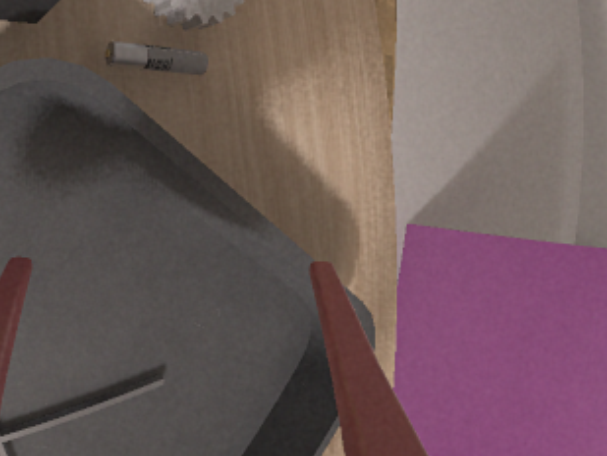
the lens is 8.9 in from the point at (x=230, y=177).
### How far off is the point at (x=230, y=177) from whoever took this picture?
8.9 in

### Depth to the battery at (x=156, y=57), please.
7 in

